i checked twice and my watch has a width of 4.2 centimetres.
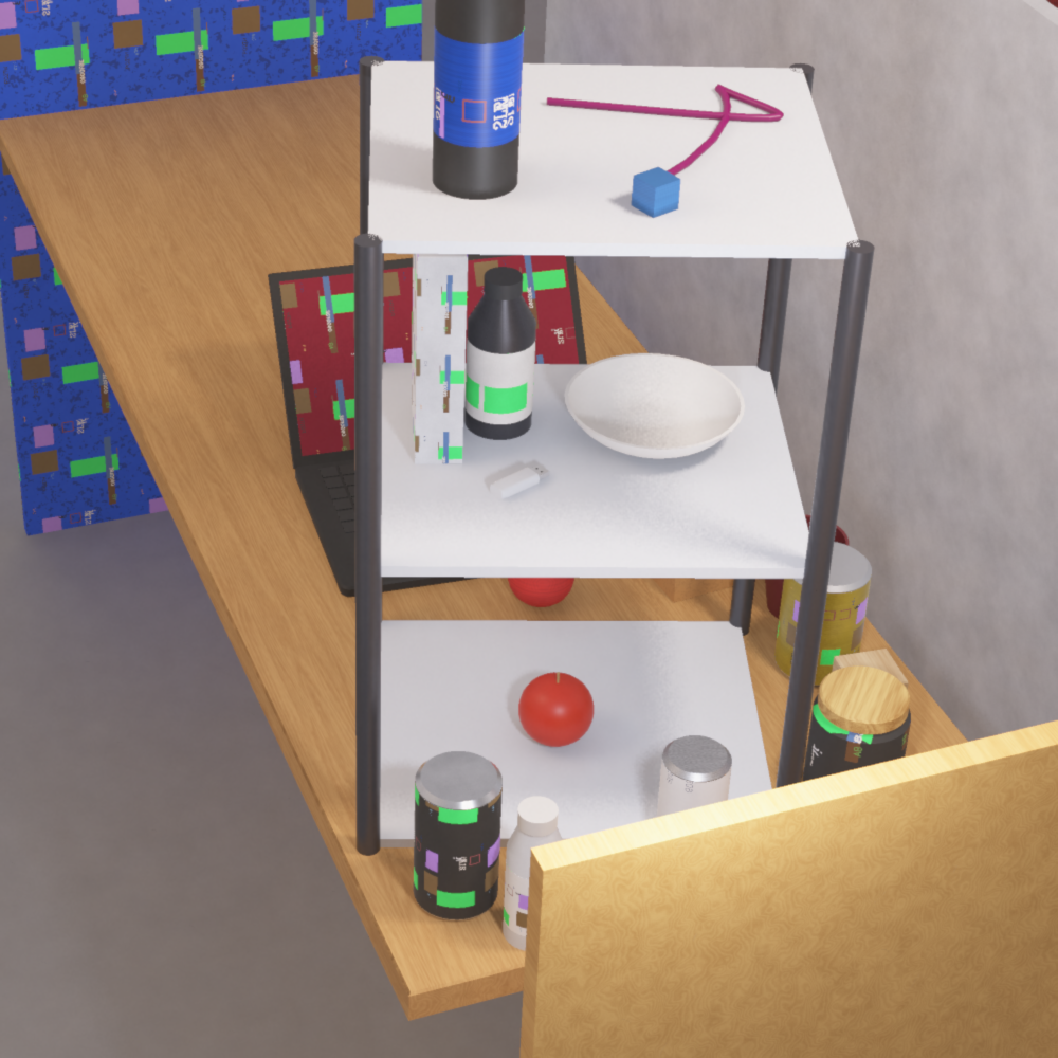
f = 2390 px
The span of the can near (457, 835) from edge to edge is 6 centimetres.
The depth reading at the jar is 190 centimetres.
